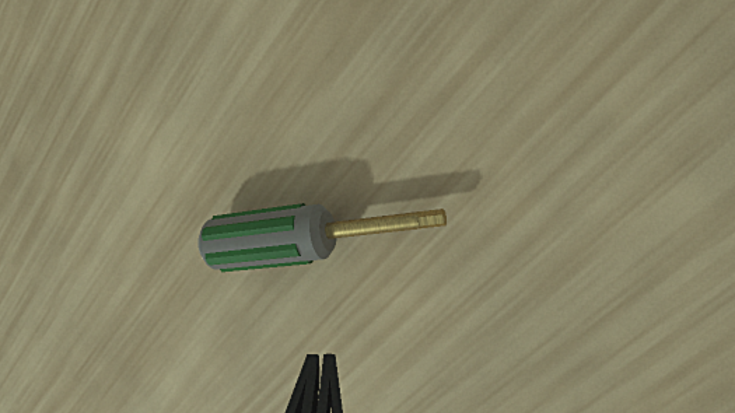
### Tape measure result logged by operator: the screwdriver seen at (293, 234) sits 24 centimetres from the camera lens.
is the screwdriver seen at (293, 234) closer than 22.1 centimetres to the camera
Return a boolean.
False

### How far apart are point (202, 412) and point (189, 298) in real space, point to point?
Around 7.7 centimetres

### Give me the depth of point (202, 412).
Around 31.8 centimetres

